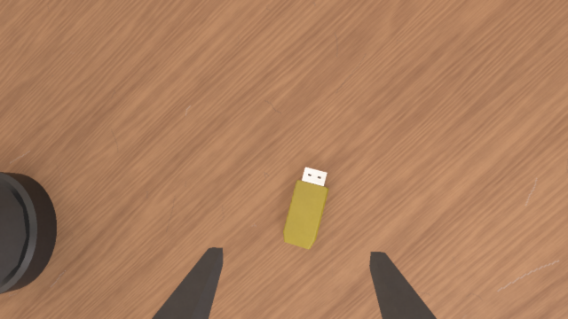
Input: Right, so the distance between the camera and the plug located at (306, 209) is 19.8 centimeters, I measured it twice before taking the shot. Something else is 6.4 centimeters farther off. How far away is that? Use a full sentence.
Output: That would be 26.2 centimeters.
